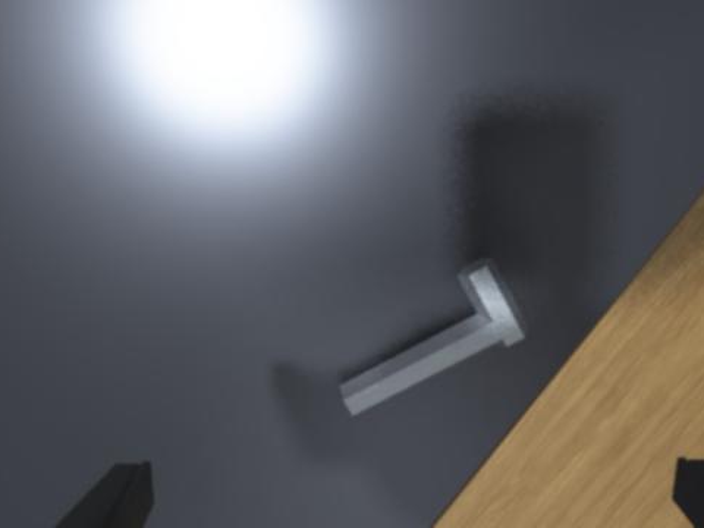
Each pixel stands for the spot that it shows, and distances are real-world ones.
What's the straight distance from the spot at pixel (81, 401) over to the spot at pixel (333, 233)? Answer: 3.1 inches
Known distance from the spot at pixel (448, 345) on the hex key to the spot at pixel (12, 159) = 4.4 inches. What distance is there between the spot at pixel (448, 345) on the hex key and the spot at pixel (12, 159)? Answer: 4.4 inches
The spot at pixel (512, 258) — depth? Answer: 6.3 inches
